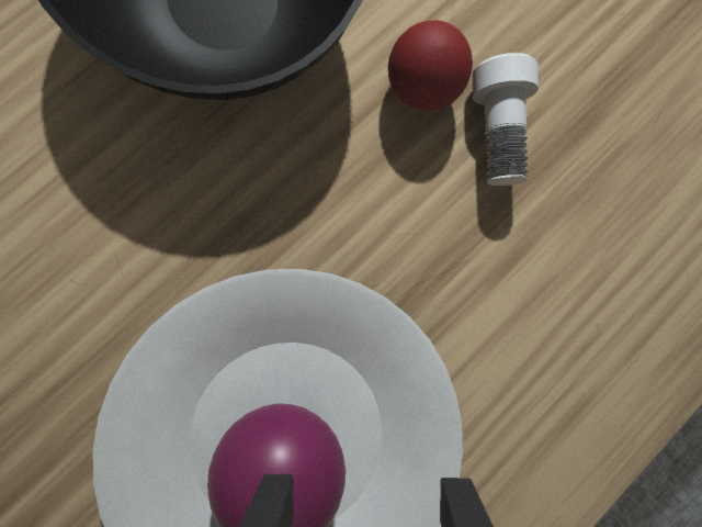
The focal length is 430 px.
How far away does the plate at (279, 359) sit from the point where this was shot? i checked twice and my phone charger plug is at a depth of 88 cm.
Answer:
The depth of the plate at (279, 359) is 21.1 cm.
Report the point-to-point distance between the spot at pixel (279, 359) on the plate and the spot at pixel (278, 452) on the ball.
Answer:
In the real scene, the spot at pixel (279, 359) on the plate and the spot at pixel (278, 452) on the ball are separated by 5.6 cm, point to point.
